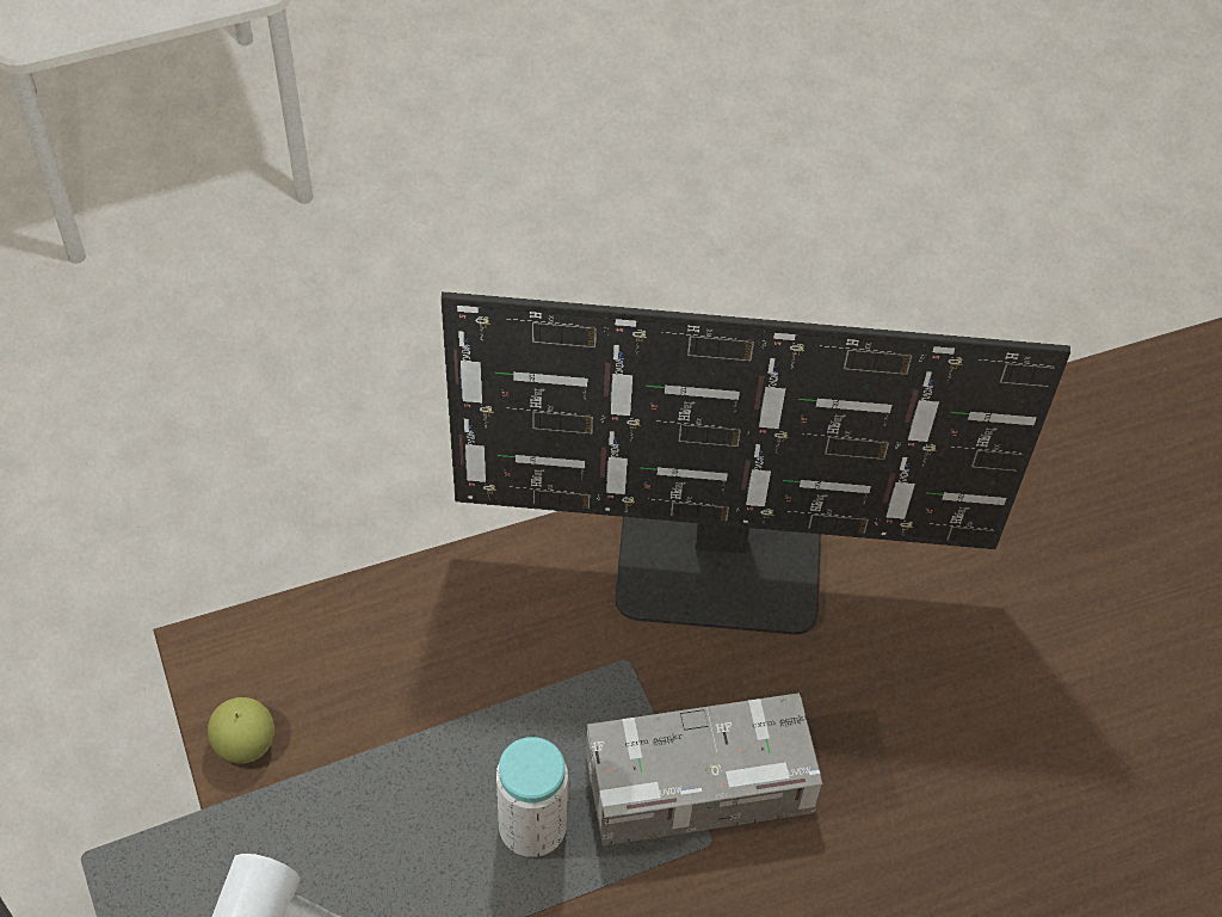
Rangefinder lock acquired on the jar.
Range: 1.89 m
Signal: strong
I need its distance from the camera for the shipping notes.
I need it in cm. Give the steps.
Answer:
Depth = 189.0 cm (as stated)
Answer: 189.0 cm
